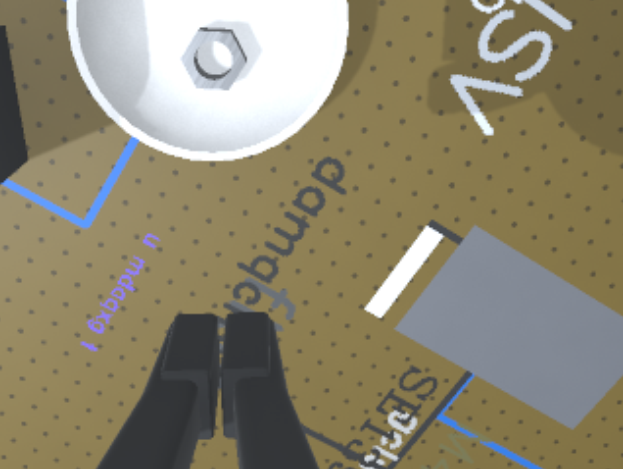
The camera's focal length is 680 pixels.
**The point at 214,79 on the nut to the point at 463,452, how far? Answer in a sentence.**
The point at 214,79 on the nut and the point at 463,452 are 19.9 cm apart.

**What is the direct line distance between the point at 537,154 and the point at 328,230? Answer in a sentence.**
As the crow flies, the point at 537,154 to the point at 328,230 is 8.5 cm.

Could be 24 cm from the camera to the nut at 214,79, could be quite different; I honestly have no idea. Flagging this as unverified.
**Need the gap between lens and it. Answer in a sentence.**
The distance from the camera to the nut at 214,79 is 22.9 cm.

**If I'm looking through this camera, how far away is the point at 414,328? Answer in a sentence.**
Relative to the camera, the point at 414,328 sits at a depth of 28.8 cm.

